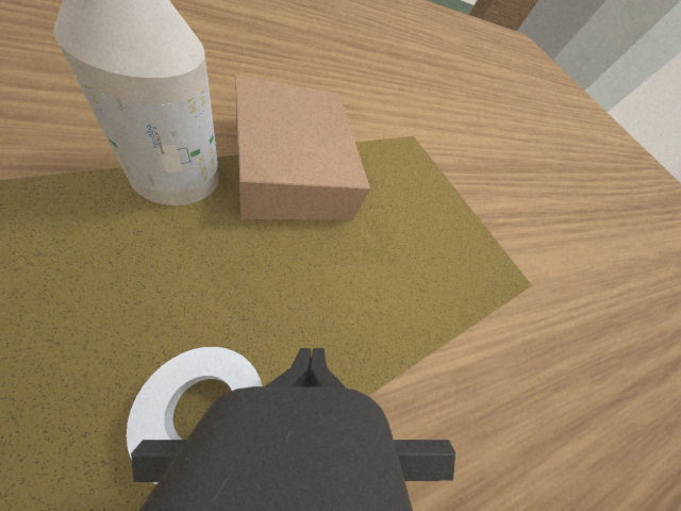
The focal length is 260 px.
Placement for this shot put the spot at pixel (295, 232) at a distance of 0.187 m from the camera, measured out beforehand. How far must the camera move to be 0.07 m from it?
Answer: That comes to 0.117 m.
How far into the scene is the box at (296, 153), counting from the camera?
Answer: That's 0.173 m.
